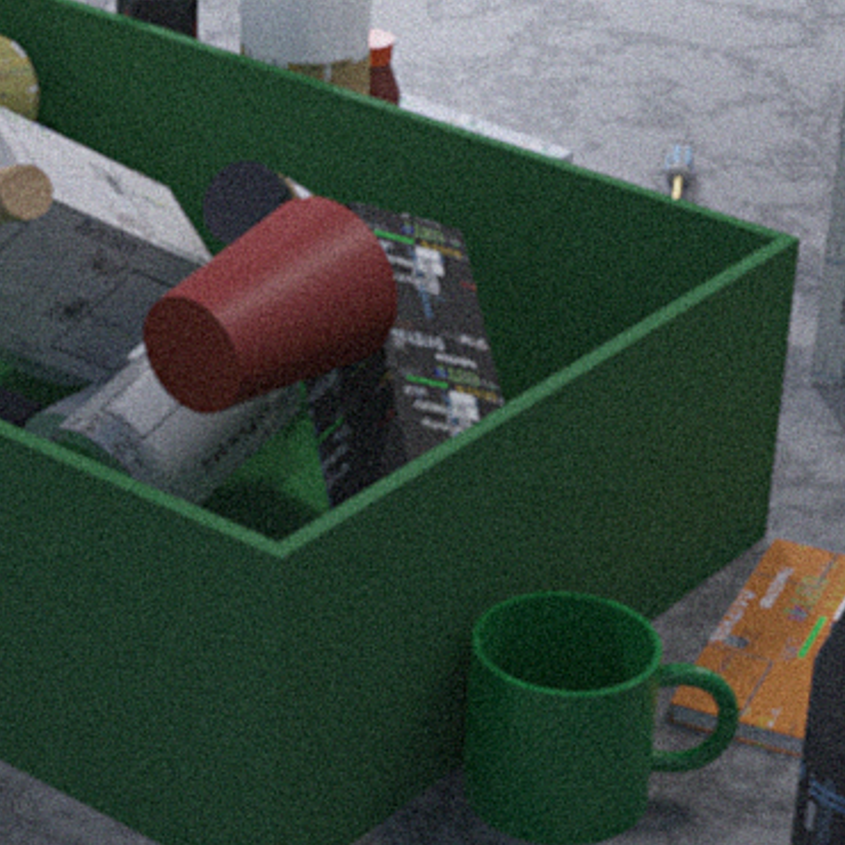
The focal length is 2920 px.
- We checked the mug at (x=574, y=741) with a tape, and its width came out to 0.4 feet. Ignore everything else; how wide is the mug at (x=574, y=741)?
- 0.4 feet
